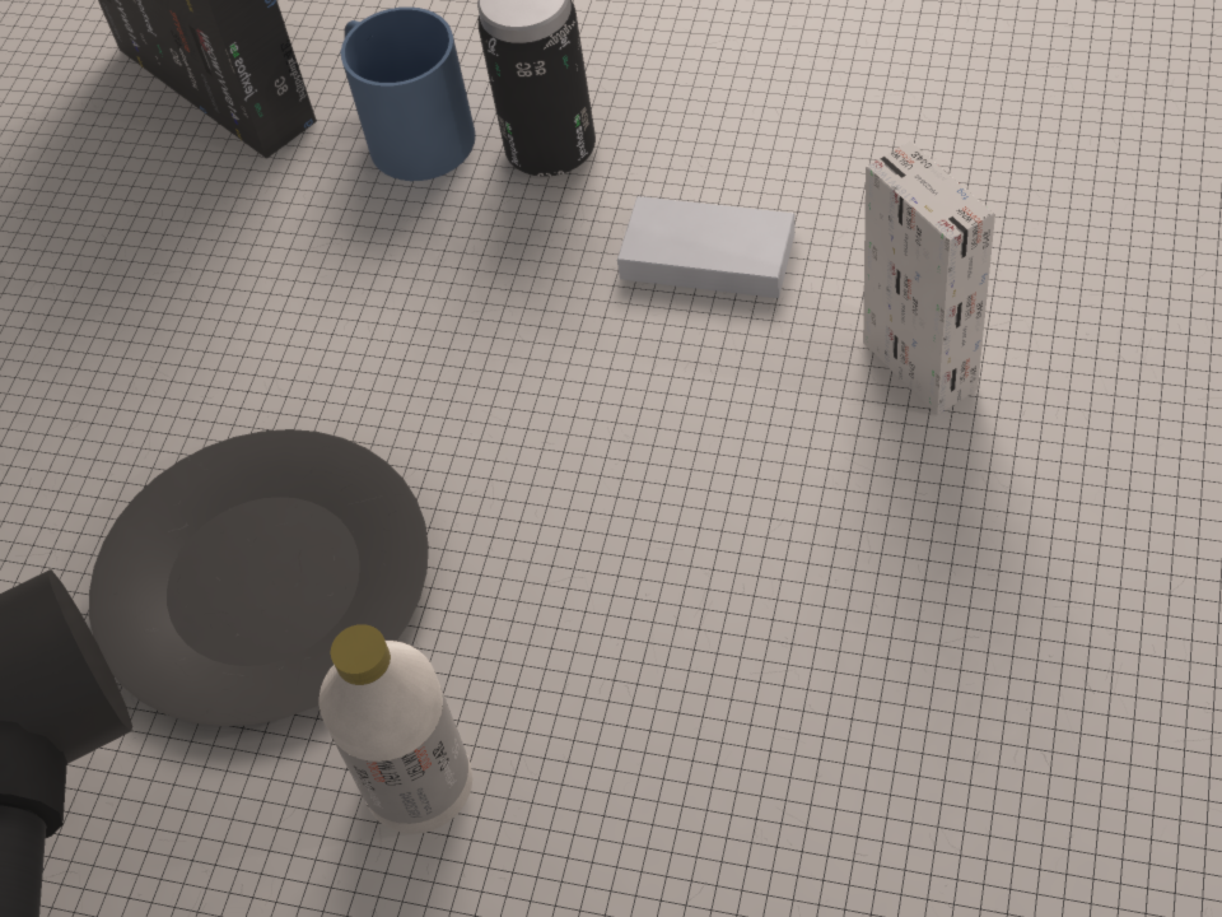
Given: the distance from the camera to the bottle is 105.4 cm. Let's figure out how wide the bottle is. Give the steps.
Depth = 105.4 cm (as stated)
Edges: (341, 753), (446, 701)
Span in the image = √((446 − 341)² + (753 − 701)²) = 117 px
Focal length ≈ 1800 px
Real span = depth × span in the image ÷ focal length = 105.4 × 117 ÷ 1800 = 6.9 cm
